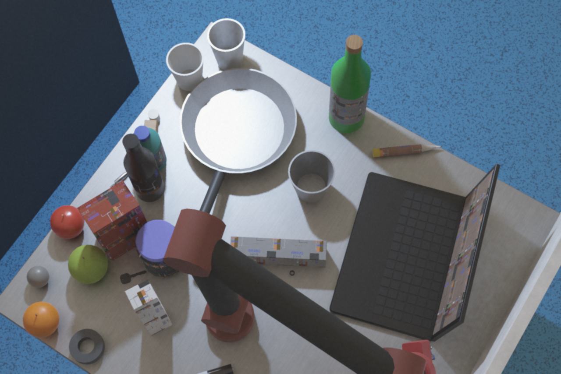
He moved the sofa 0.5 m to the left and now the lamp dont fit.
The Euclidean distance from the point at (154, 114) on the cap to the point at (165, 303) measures 0.4 m.
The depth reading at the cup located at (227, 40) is 1.94 m.
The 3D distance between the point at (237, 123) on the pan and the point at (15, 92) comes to 0.56 m.
